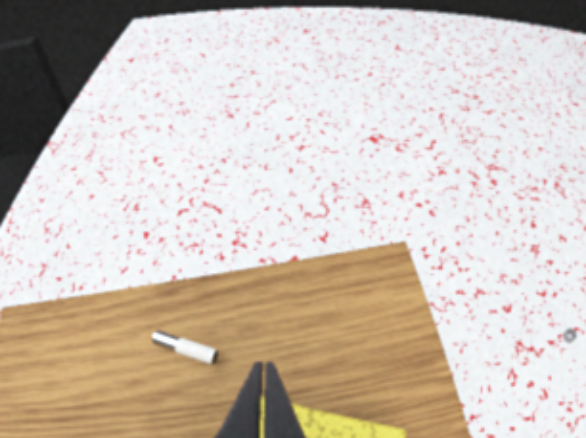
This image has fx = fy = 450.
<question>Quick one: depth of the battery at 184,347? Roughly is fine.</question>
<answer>27 cm</answer>
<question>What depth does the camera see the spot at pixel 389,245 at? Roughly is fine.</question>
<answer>33 cm</answer>
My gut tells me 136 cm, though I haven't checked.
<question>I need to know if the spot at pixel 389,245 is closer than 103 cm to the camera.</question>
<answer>Yep</answer>
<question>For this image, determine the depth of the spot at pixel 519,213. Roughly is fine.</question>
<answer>34 cm</answer>
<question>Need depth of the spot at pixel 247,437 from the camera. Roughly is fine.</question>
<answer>9 cm</answer>
